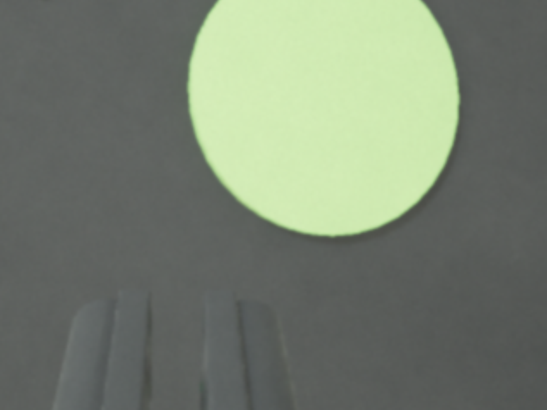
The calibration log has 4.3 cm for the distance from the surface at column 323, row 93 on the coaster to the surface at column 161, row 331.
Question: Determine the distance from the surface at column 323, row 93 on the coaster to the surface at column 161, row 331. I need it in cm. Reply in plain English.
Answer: Straight-line distance, the surface at column 323, row 93 on the coaster to the surface at column 161, row 331: 4.3 cm.

